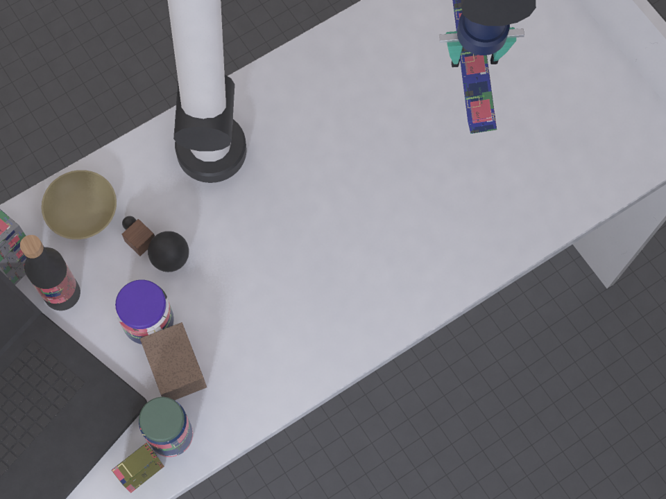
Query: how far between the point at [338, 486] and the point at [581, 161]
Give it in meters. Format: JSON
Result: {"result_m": 0.94}
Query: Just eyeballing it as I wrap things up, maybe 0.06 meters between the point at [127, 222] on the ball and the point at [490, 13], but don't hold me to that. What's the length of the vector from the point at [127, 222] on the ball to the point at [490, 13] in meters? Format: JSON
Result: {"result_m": 0.75}
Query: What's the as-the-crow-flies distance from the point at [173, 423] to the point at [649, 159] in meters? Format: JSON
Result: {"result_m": 0.92}
